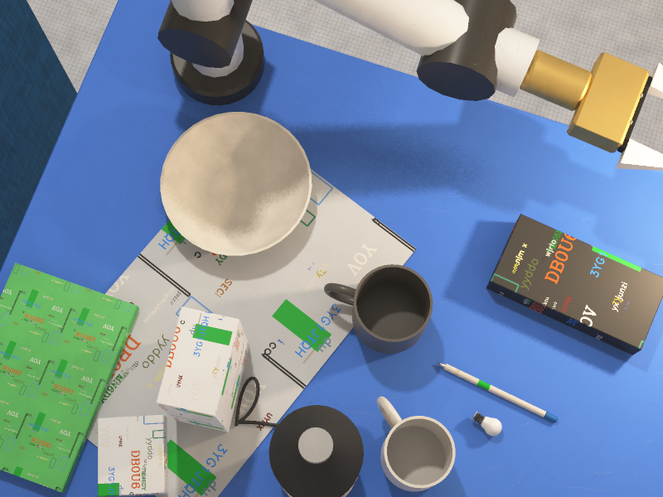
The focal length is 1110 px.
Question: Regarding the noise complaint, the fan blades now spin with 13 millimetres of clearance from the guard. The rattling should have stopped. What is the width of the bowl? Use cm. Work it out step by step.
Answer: Depth: about 130.3 cm
Edge pixels: (161, 183), (311, 183)
Apparent size = 311 - 161 = 150 px
True size = depth * apparent size / focal length = 130.3 * 150 / 1110 = 17.6 cm
